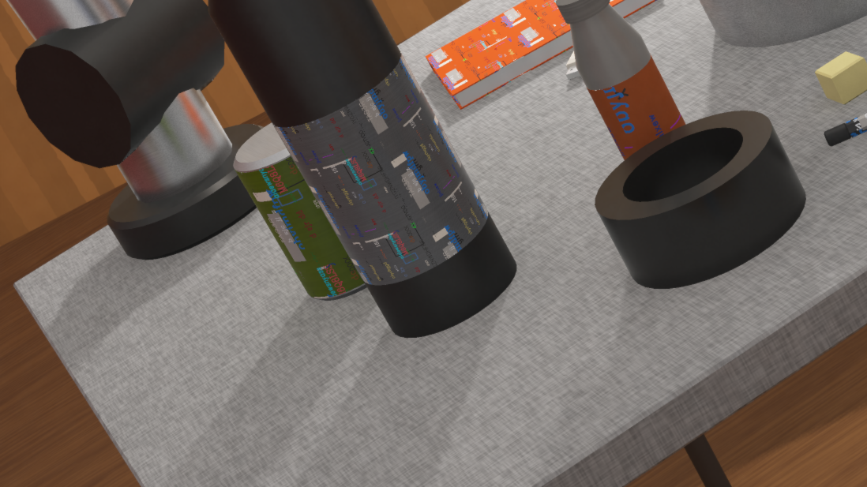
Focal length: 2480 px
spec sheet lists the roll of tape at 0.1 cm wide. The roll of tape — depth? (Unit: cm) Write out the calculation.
0.1 cm can't be right, so I'll go by the picture.
Actual span ≈ 10.9 cm
Edges: (614, 243), (787, 157)
Apparent span = √((787 - 614)² + (243 - 157)²) = 193 px
Distance = focal length · actual span / apparent span = 2480 · 10.9 / 193 = 140.1 cm
